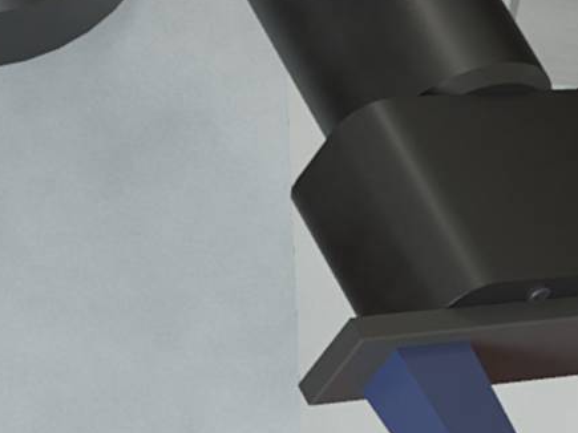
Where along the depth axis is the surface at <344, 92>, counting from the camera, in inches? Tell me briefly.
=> Close to 33.4 in.
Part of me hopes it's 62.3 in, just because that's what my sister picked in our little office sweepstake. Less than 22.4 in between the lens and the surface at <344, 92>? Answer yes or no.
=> no
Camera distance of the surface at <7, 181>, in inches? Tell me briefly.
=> I'd say 40.7 in.
